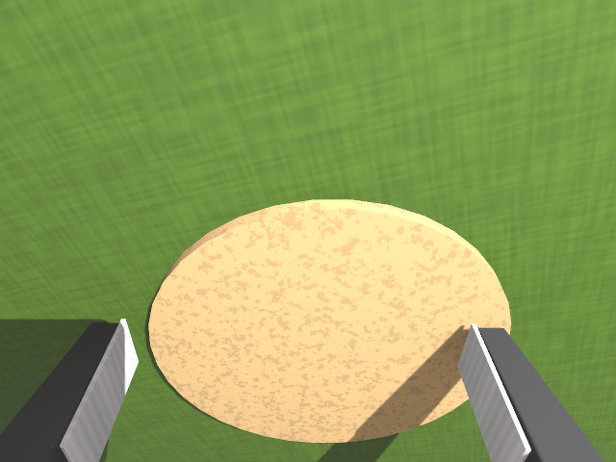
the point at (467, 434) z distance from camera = 16 cm
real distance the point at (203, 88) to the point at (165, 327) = 7 cm
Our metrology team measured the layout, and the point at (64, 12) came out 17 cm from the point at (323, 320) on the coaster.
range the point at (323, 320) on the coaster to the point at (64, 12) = 17 cm
